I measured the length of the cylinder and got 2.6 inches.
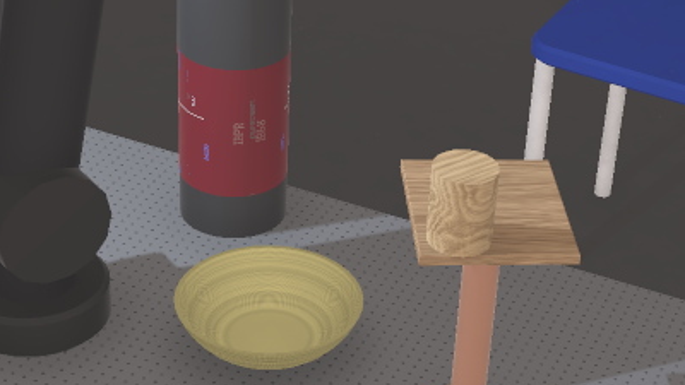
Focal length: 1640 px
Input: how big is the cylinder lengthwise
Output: 2.6 inches
